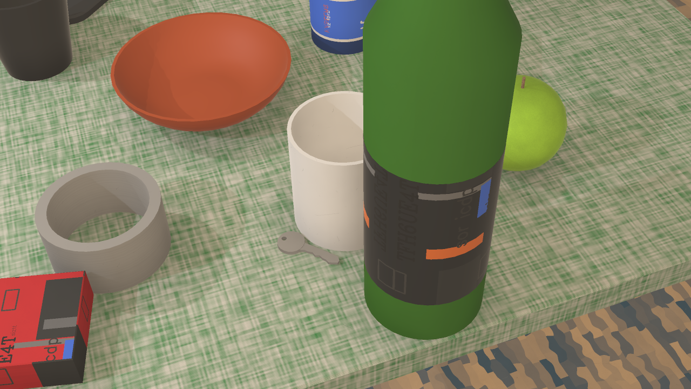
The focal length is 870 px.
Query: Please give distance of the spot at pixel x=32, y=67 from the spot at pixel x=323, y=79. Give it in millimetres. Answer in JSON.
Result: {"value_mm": 276}
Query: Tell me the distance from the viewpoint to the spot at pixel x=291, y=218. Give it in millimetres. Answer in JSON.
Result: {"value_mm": 704}
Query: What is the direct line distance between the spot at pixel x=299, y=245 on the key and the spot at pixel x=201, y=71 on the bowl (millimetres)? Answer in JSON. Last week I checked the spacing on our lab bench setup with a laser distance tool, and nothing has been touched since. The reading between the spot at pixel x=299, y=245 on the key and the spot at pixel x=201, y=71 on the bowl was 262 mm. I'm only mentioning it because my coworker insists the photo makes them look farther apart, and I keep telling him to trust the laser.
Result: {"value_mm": 262}
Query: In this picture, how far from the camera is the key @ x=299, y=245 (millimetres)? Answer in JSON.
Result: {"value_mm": 725}
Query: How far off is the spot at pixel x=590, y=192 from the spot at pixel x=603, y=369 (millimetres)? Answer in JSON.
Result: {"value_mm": 723}
